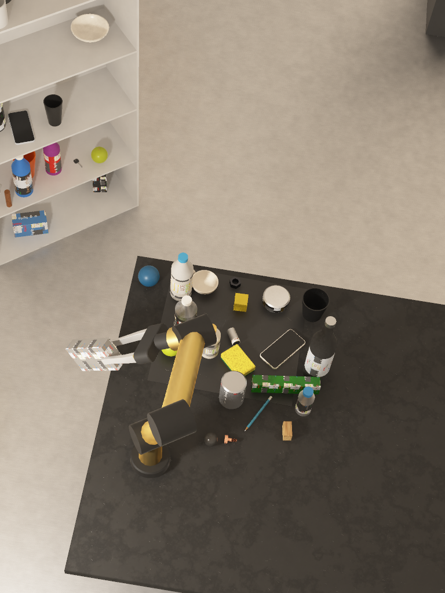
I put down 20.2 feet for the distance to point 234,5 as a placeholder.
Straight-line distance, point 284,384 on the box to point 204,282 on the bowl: 1.5 feet.
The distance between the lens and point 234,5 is 16.6 feet.
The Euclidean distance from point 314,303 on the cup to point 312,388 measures 1.2 feet.
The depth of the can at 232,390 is 9.7 feet.
